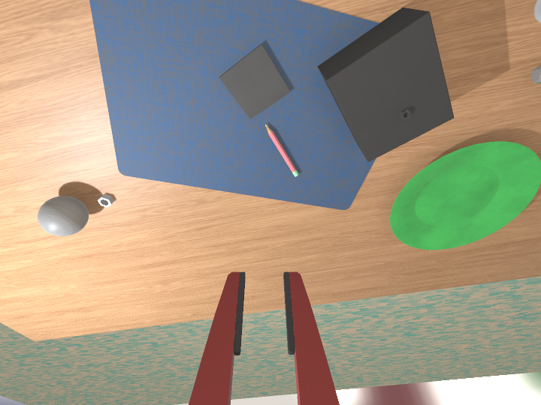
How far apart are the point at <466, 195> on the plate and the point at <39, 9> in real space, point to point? roughly 0.654 meters
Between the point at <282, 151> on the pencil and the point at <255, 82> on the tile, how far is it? Approximately 0.104 meters.
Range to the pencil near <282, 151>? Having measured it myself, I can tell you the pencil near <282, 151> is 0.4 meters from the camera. That's 0.4 meters.
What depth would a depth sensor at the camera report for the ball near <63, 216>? 0.413 meters.
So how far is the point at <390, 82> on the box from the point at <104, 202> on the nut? 0.471 meters
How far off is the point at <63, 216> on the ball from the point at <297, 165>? It comes to 0.376 meters.
